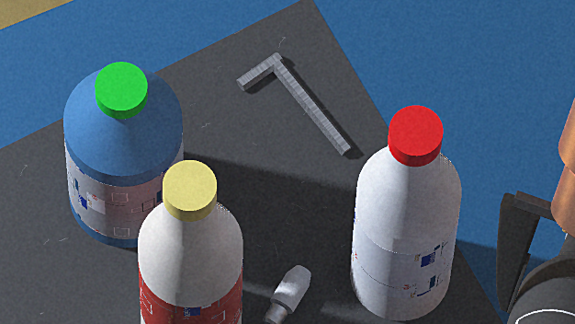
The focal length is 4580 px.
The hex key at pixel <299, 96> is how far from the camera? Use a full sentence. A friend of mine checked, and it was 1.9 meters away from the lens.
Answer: The camera sees the hex key at pixel <299, 96> at a depth of 1.9 meters.
